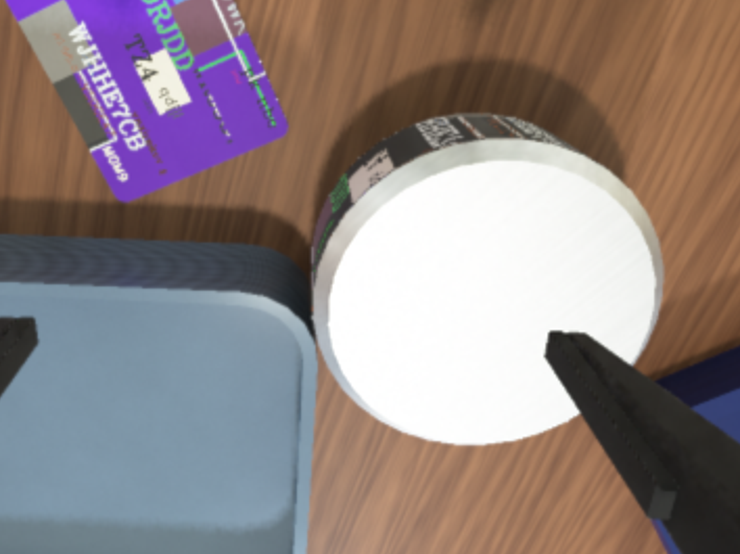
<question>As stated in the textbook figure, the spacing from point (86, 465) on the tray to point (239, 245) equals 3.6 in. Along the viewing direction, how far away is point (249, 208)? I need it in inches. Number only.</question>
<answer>6.5</answer>
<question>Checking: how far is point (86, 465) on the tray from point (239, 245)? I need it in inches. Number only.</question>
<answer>3.6</answer>
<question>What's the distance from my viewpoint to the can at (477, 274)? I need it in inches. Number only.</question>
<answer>5.6</answer>
